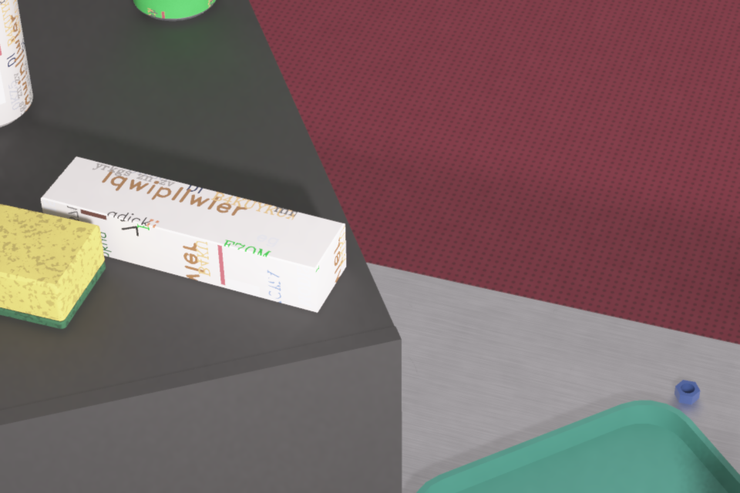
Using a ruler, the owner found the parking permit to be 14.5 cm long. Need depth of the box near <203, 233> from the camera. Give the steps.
Actual span ≈ 20.3 cm
Edge pixels: (43, 196), (343, 271)
Span in pixels = √((343 − 43)² + (271 − 196)²) = 309 px
Focal length ≈ 1840 px
Distance = focal length × actual span ÷ span in pixels = 1840 × 20.3 ÷ 309 = 120.9 cm
